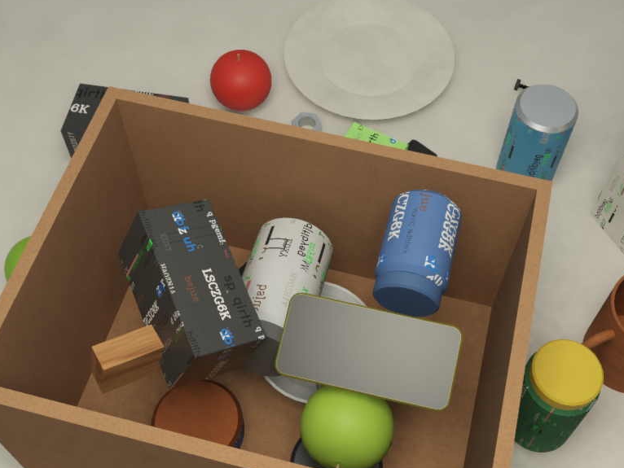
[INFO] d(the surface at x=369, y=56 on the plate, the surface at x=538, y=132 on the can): 28.6 centimetres
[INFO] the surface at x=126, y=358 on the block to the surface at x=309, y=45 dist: 54.4 centimetres
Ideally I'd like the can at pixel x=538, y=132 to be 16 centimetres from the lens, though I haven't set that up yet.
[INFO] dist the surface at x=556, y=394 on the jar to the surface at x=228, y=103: 51 centimetres
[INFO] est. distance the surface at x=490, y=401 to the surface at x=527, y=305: 9.5 centimetres
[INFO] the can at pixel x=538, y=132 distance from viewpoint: 89.2 centimetres
